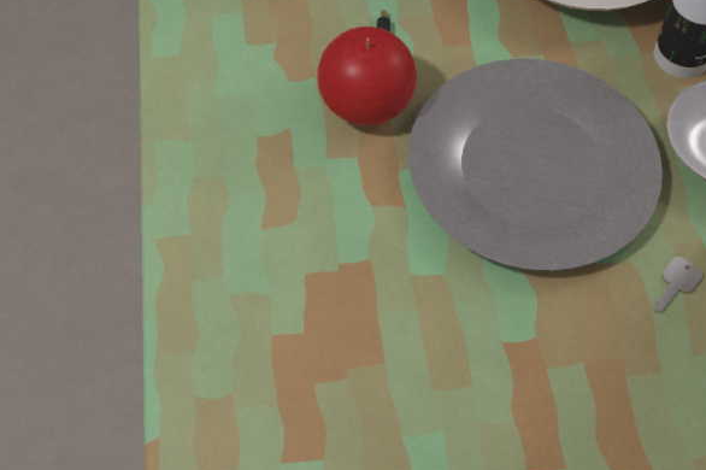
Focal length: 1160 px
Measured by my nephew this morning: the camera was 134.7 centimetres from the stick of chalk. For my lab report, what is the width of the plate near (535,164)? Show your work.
Depth ~ 92.1 cm
Opposite edges: (409, 164), (660, 164)
Size in pixels = 660 - 409 = 251 px
Real size = depth * size in pixels / focal length = 92.1 * 251 / 1160 = 19.9 cm
